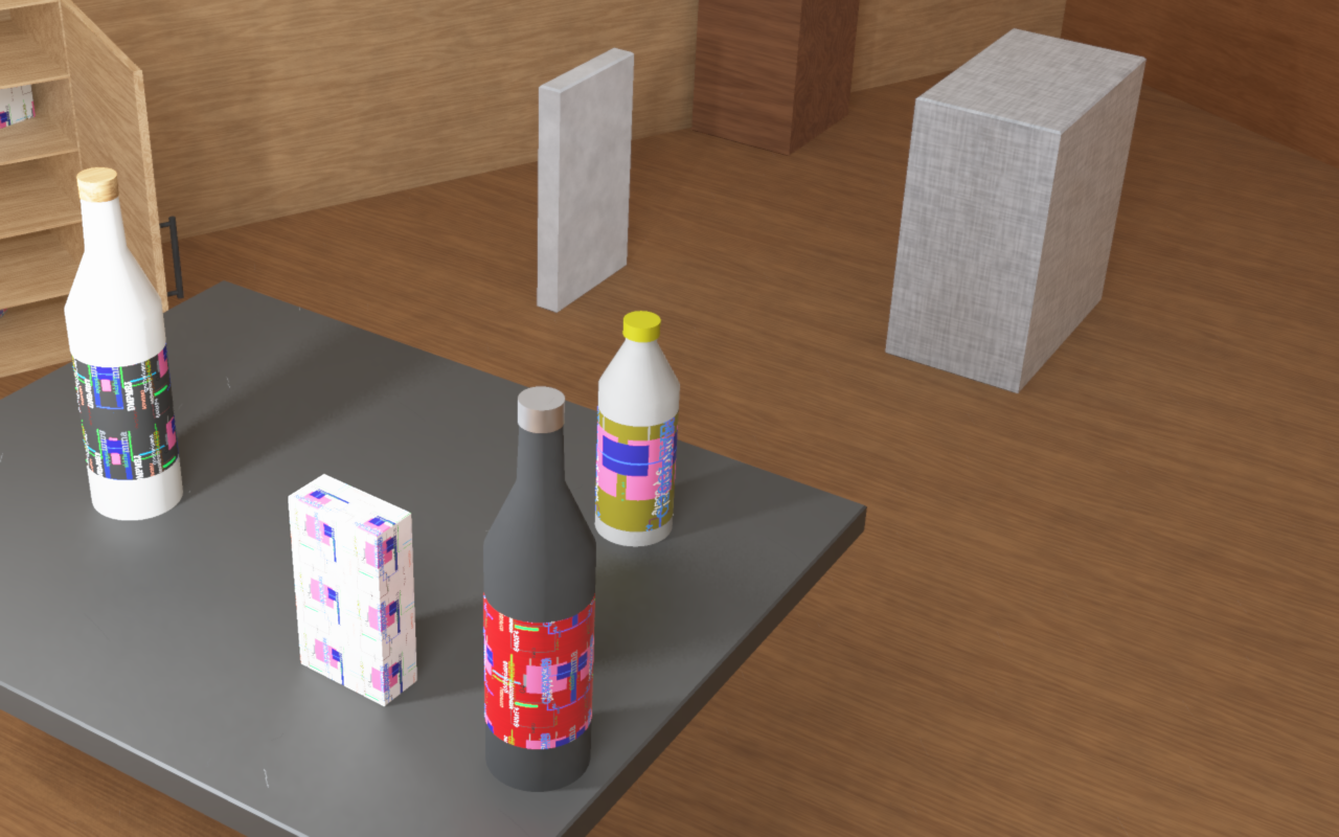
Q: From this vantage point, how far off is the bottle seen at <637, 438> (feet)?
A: About 4.9 ft from the camera.
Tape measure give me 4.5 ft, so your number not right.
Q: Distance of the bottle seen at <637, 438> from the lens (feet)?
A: 4.5 ft from the camera.
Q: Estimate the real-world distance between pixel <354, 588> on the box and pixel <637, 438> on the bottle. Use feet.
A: Straight line: 0.9 ft.
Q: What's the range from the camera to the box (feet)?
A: The camera is 4 ft from the box.
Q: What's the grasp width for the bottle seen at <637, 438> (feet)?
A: 0.2 ft wide.
